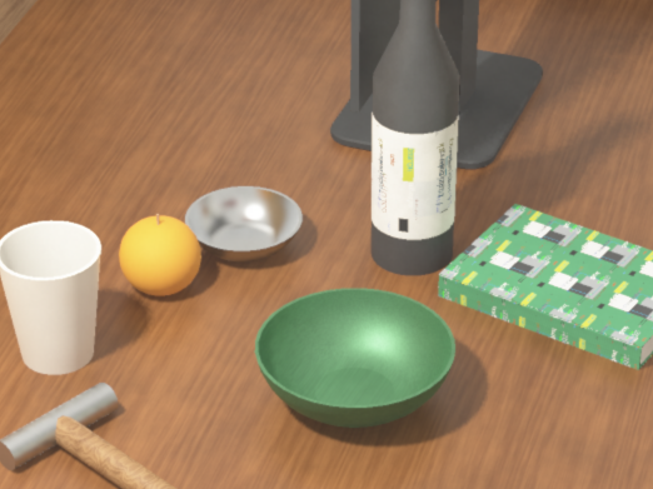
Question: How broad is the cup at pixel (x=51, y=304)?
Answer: about 0.08 meters

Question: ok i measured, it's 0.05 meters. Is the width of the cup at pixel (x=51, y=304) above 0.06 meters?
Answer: no

